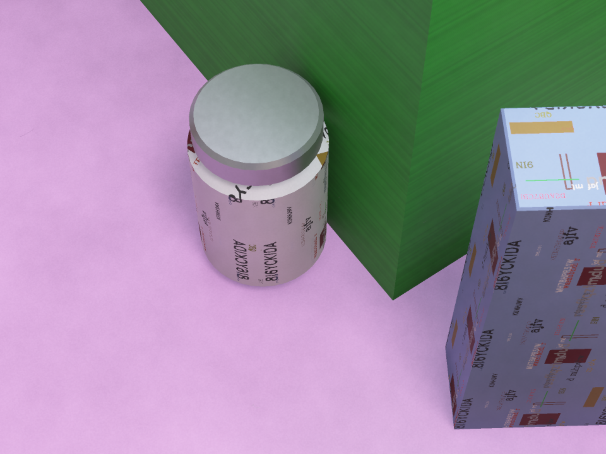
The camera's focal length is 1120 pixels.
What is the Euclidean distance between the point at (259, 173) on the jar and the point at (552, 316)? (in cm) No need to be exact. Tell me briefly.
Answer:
Estimated: 13 cm.
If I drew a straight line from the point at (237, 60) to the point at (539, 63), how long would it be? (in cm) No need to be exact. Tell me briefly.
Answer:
About 16 cm, straight-line.
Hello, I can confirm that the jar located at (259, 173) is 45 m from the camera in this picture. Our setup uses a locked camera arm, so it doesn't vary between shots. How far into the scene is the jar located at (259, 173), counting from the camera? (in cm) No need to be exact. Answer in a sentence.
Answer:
Roughly 45 cm. The 45 m figure must have the wrong number or unit.
